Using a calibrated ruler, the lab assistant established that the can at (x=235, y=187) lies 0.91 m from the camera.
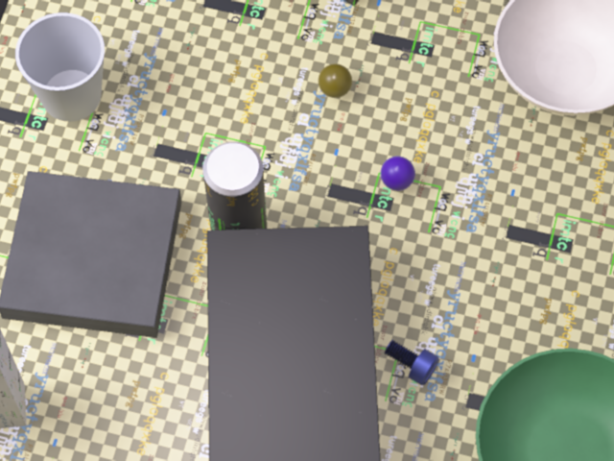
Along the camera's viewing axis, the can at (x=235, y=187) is 0.91 m out.
